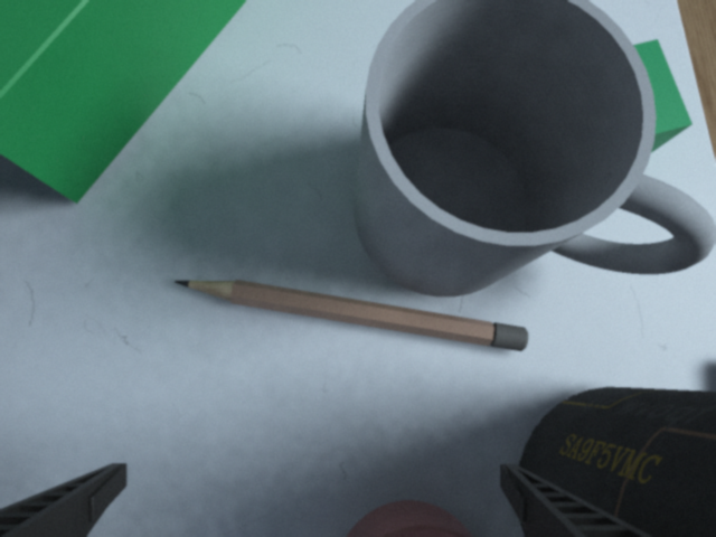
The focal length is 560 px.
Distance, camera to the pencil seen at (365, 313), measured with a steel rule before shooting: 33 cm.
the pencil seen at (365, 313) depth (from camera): 33 cm.
